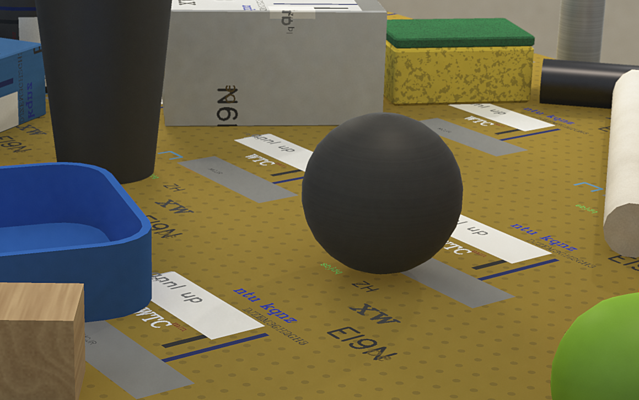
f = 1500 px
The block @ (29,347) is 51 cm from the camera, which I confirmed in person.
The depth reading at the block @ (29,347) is 51 cm.
